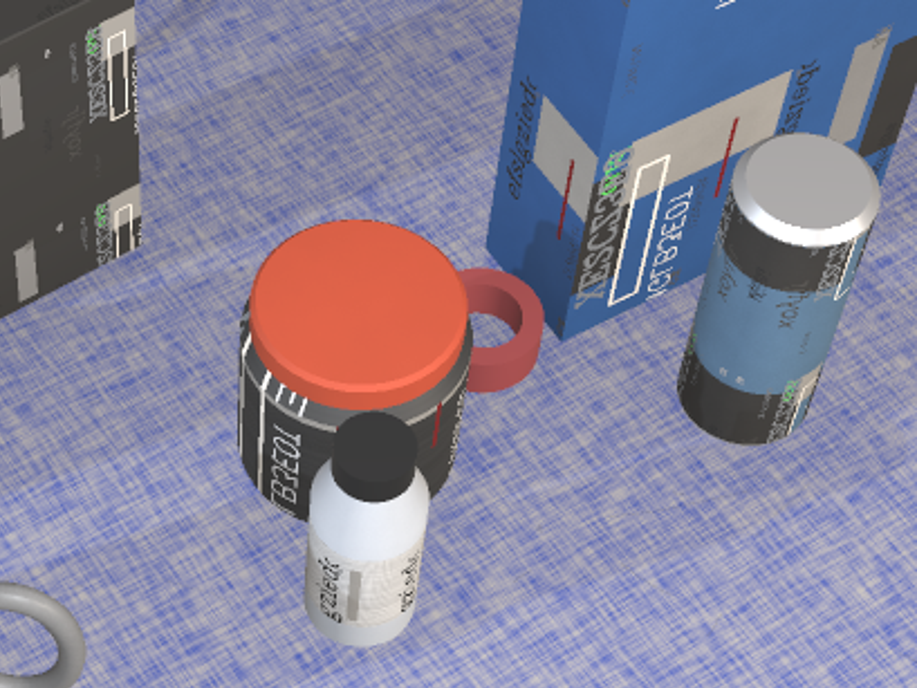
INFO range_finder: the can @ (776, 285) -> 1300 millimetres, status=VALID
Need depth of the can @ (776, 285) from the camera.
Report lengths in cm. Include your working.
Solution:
Depth = 130.0 cm (from the question)
So the depth is 130.0 cm.
